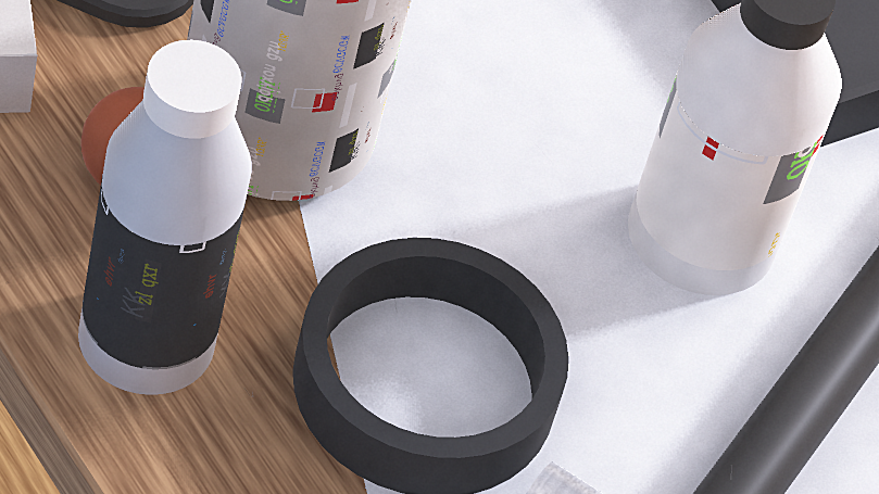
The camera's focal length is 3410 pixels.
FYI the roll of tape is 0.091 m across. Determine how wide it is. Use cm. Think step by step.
Physical size = 9.1 cm (as stated)
So the width is 9.1 cm.
